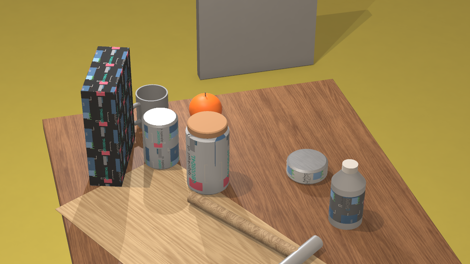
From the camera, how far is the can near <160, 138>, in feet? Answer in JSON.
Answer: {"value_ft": 6.4}
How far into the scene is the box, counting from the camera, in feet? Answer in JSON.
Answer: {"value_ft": 6.1}
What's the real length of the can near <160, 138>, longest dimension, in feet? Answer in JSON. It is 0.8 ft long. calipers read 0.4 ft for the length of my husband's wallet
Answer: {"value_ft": 0.8}
